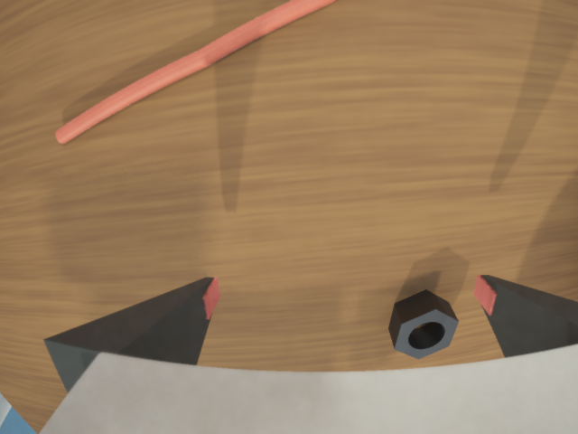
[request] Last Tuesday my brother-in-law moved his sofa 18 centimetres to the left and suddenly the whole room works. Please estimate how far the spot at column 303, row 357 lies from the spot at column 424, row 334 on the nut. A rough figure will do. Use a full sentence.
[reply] Measured point to point, the spot at column 424, row 334 on the nut and the spot at column 303, row 357 are 6 centimetres apart.
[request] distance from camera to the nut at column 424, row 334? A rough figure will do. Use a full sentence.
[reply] Seen from the camera, the nut at column 424, row 334 lies at a depth of 14 centimetres.
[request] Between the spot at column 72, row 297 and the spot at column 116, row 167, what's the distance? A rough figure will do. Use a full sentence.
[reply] A string stretched from the spot at column 72, row 297 to the spot at column 116, row 167 would measure 8 centimetres.
